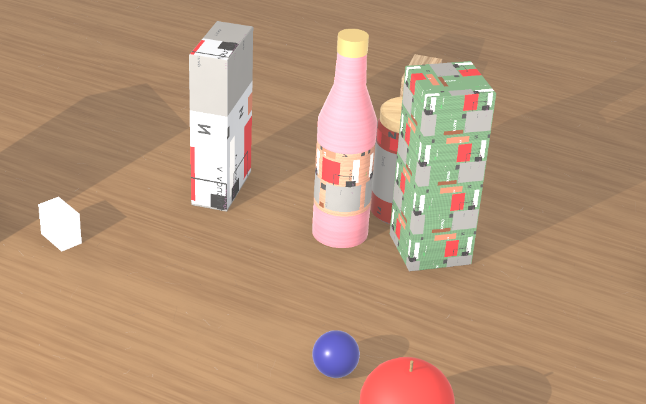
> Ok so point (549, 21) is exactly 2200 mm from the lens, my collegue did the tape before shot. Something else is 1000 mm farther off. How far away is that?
That comes to 3200 mm.
